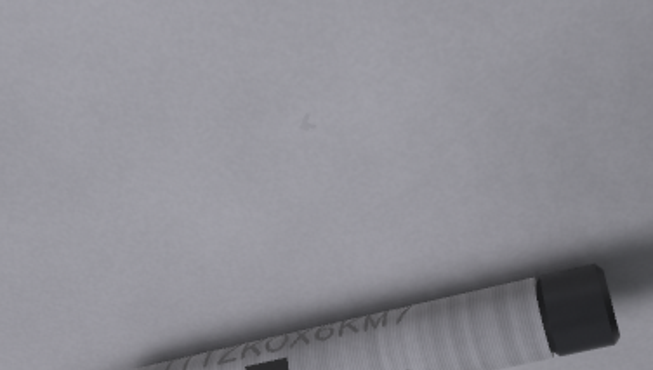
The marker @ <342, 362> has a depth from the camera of 135 millimeters.
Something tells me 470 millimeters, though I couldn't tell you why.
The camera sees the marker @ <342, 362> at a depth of 135 millimeters.
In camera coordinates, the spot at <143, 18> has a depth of 120 millimeters.
